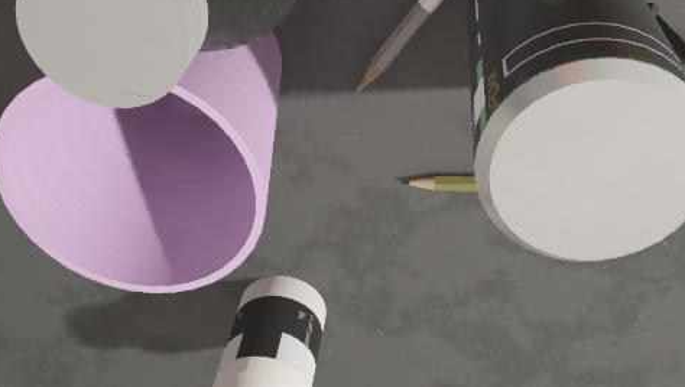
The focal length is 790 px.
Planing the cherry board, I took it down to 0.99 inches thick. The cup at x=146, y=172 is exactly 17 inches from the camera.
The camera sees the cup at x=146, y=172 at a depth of 17 inches.
